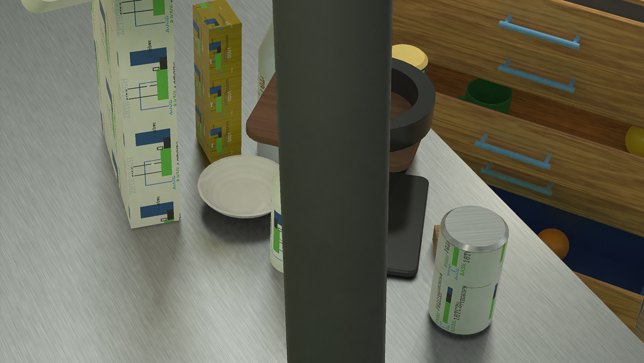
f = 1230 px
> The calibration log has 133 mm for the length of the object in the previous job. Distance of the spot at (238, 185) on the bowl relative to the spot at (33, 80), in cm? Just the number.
32.6
